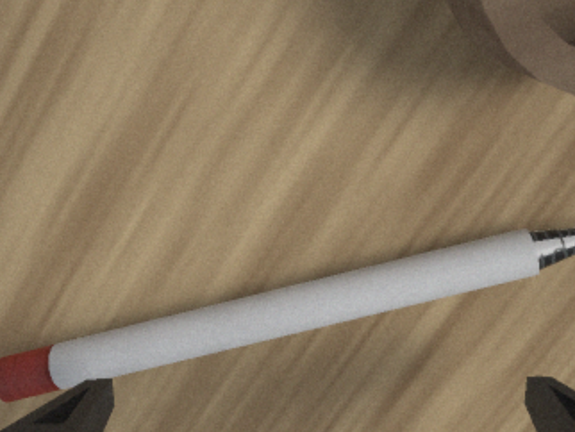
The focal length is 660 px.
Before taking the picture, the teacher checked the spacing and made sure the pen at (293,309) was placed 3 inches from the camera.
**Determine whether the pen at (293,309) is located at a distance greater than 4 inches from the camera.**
No.

